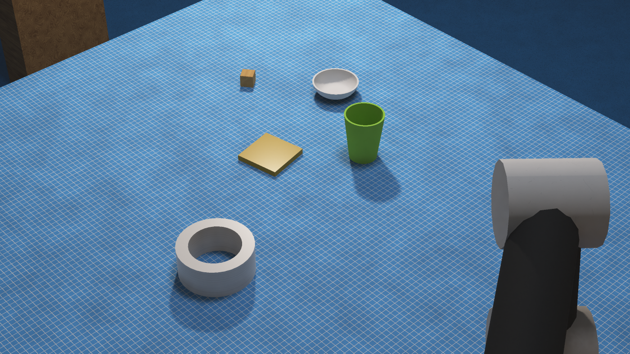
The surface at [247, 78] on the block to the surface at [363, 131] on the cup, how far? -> Approx. 11.9 inches.
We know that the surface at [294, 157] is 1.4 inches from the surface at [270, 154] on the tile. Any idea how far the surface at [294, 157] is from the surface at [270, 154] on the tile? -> 1.4 inches.
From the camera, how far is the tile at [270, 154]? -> Approx. 60.2 inches.
